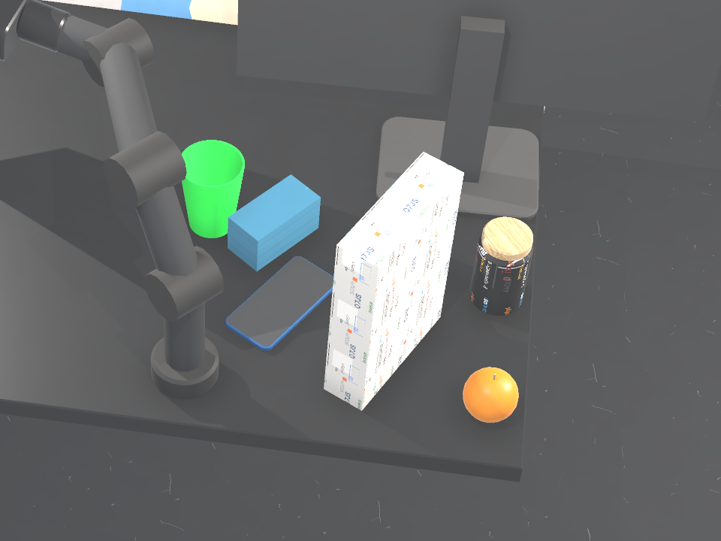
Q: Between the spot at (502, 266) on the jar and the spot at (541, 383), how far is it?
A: 0.88 metres.
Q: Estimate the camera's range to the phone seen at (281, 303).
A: 2.22 metres.
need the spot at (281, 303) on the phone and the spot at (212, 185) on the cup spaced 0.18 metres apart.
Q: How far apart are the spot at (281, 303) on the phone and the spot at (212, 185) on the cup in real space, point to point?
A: 0.17 metres.
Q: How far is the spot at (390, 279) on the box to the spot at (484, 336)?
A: 0.27 metres.
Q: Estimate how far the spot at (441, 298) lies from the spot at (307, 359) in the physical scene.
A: 0.19 metres.
